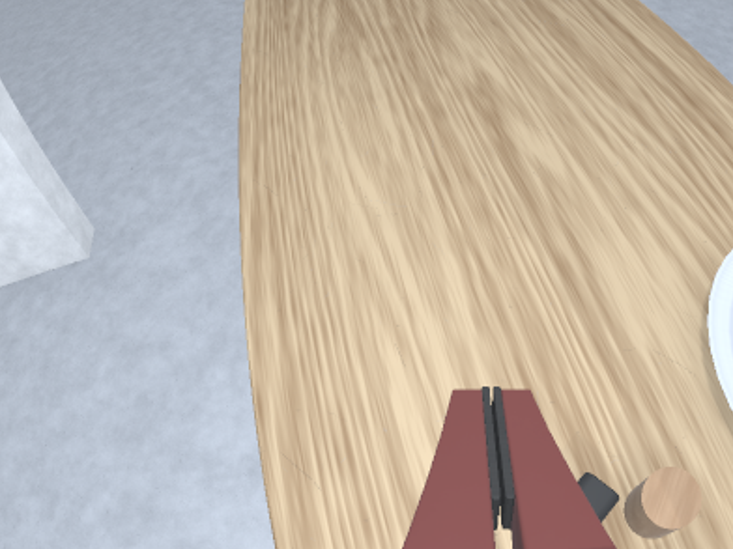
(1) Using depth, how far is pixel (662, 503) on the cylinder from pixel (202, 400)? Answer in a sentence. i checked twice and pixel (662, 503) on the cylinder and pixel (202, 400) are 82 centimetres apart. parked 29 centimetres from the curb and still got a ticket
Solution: The answer is 82 centimetres.
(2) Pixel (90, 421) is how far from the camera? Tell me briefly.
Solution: 89.5 centimetres.
